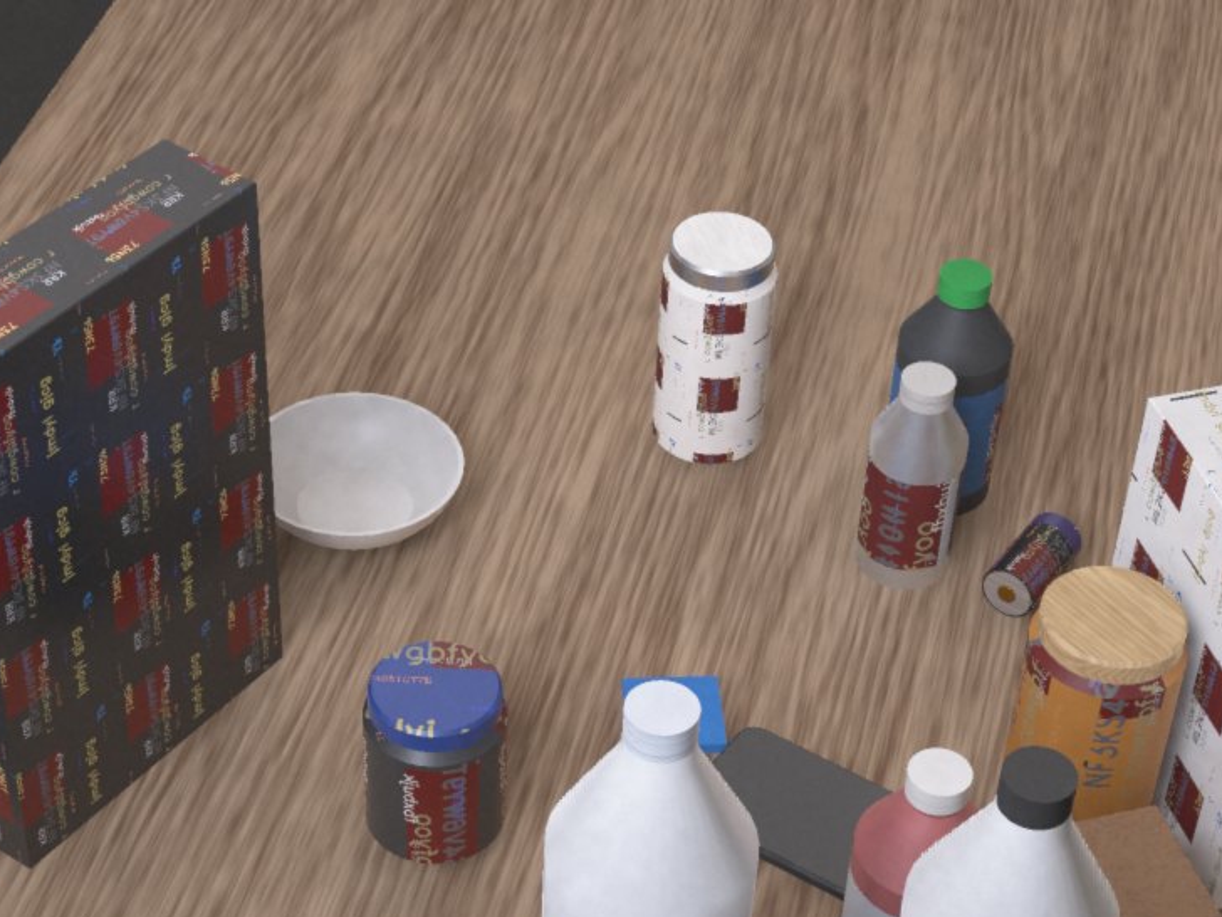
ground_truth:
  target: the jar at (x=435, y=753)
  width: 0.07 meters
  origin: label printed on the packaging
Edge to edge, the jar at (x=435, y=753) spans 0.07 meters.
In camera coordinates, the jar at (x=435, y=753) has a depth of 1.37 meters.
